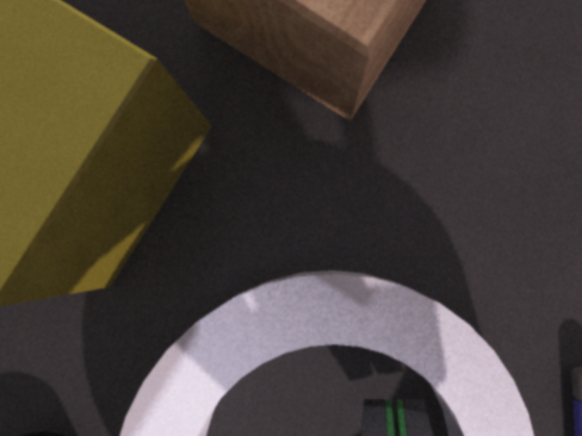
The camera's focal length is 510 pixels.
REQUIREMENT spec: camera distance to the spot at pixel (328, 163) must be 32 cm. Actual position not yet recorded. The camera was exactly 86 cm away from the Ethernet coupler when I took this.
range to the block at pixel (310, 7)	10.7 cm
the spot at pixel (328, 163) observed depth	16.2 cm
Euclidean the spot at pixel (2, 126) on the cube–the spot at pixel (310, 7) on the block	6.5 cm
